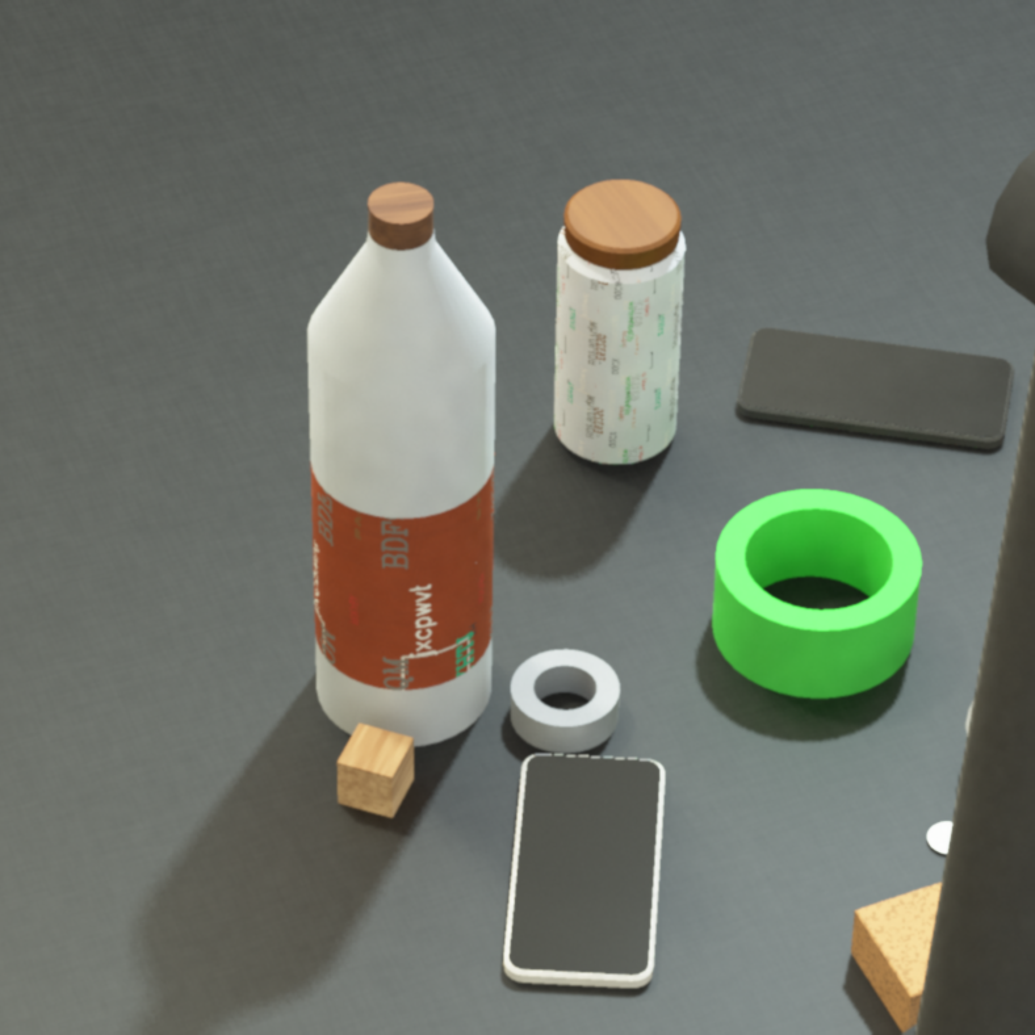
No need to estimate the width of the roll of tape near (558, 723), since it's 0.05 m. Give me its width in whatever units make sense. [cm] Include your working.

Actual size = 5.0 cm (your figure)
Answer: 5.0 cm
